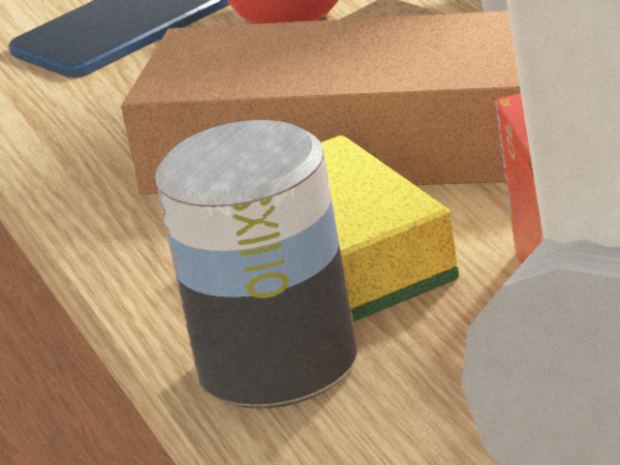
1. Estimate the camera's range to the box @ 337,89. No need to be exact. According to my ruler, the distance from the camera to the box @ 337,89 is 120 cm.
120 cm
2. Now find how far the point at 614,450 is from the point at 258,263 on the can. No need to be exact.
~27 cm
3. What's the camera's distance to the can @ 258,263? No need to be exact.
~102 cm
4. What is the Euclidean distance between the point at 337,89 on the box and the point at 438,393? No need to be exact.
~21 cm
